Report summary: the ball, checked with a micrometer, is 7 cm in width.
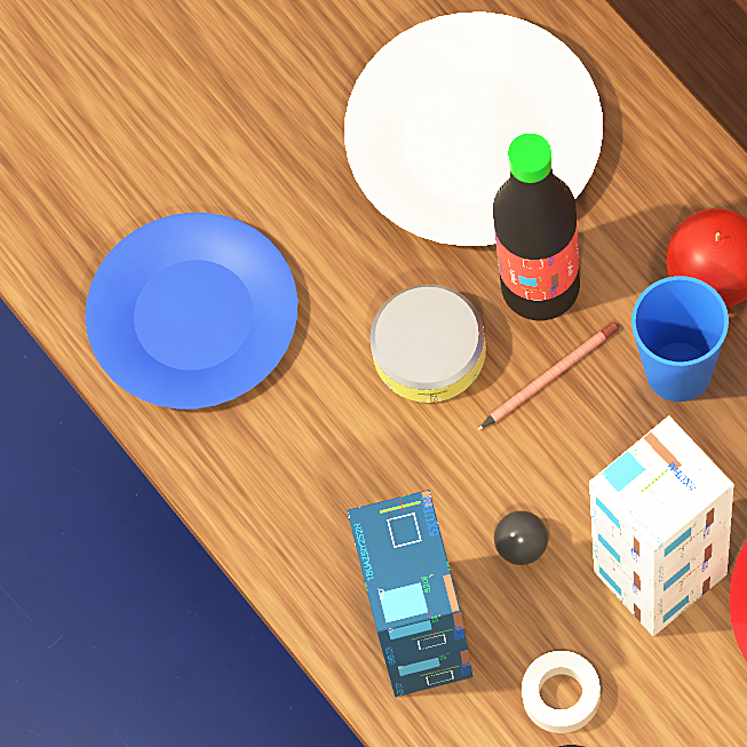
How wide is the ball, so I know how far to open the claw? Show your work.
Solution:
Actual size ≈ 7.0 cm (given)
No estimate is needed, so the answer is 7.0 cm.
